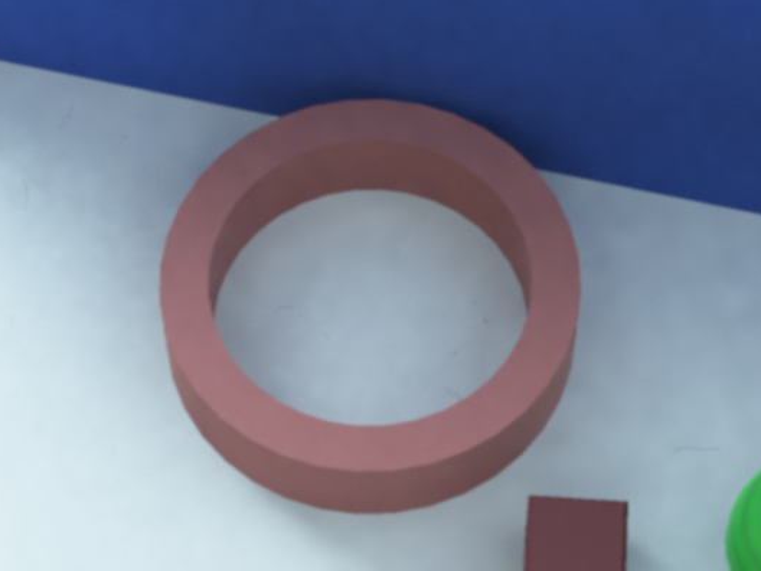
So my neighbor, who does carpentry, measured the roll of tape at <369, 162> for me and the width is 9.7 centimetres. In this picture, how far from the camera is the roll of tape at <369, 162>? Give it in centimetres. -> 71.6
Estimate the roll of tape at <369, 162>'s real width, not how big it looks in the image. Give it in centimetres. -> 9.7
